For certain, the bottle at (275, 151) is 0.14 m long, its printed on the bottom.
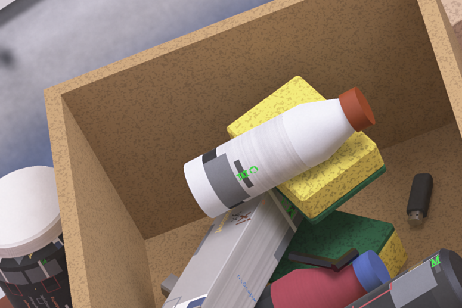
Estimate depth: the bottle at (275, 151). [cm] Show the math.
True size ≈ 14.0 cm (given)
Opposite edges: (192, 194), (368, 104)
Apparent size = √((368 - 192)² + (194 - 104)²) = 198 px
Focal length ≈ 2570 px
Distance = focal length · true size / apparent size = 2570 · 14.0 / 198 = 181.7 cm
